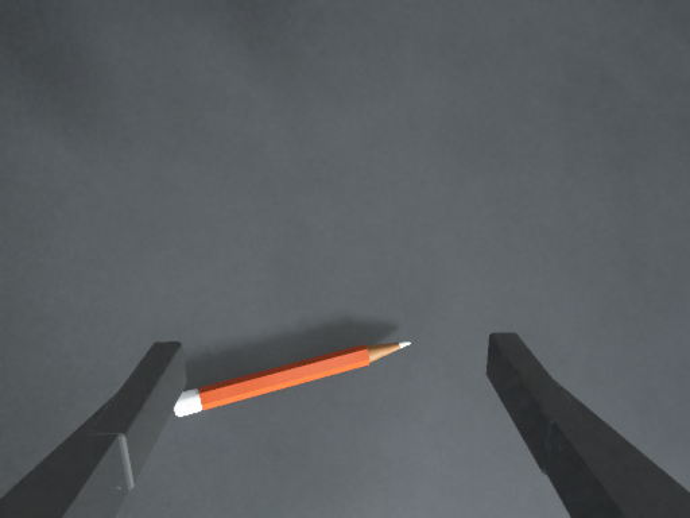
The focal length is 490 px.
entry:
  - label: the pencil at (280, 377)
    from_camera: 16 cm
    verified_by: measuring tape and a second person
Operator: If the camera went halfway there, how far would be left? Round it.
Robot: 8 cm
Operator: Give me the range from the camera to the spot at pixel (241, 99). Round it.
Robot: 19 cm
